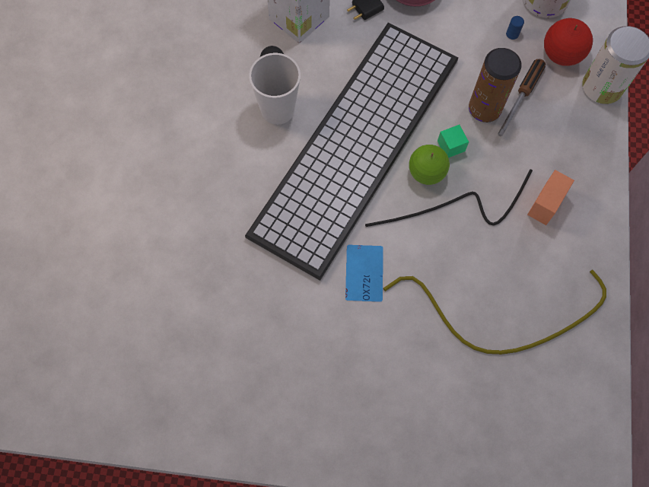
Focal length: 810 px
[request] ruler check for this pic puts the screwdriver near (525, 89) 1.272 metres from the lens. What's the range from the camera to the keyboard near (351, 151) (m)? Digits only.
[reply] 1.237
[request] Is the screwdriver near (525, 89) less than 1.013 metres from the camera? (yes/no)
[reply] no
